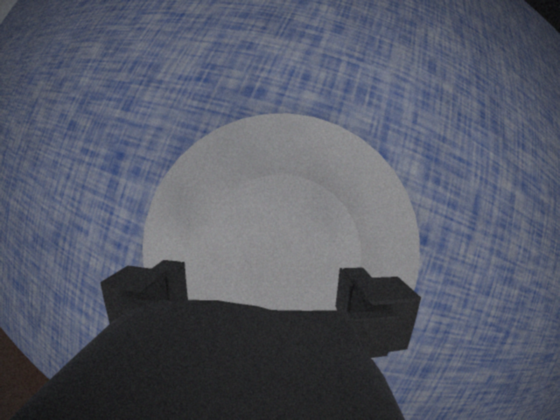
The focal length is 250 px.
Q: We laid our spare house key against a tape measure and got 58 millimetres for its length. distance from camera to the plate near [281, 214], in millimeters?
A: 186 millimetres.
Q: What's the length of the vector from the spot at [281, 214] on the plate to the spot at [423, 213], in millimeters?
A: 118 millimetres.
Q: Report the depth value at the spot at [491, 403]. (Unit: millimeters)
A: 166 millimetres.
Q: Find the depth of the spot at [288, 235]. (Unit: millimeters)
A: 184 millimetres.
